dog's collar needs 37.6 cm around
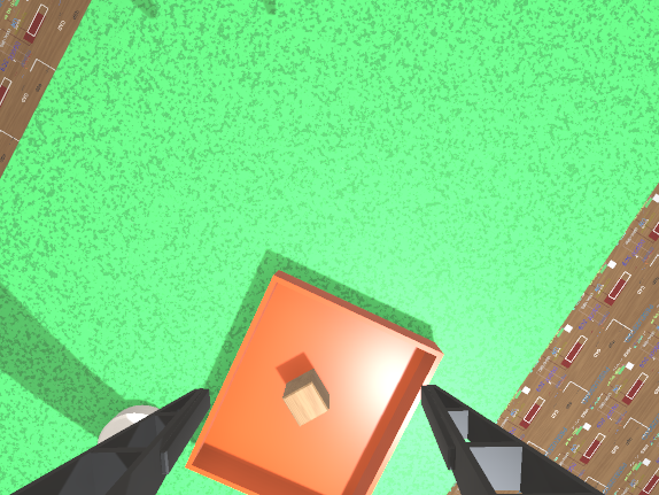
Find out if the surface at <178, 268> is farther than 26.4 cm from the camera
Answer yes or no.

Yes

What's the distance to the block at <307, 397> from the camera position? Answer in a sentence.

It's about 37.6 cm away.

